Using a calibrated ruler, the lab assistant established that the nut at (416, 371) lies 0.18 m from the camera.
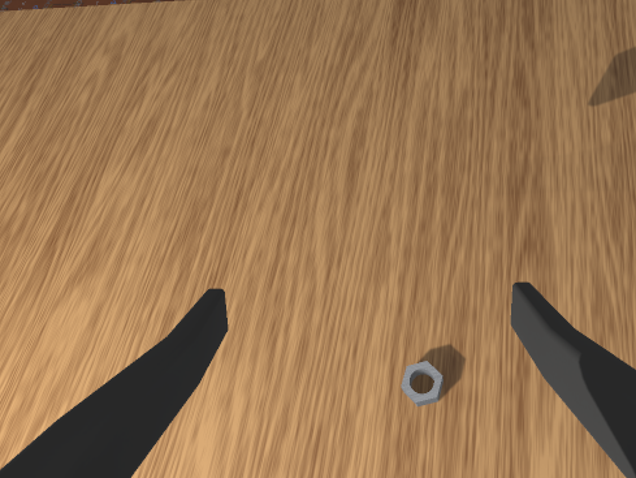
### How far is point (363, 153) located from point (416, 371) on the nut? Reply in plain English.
Measured in 3D, the distance from point (416, 371) on the nut to point (363, 153) is 0.1 m.

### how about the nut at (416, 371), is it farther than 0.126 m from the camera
Yes.

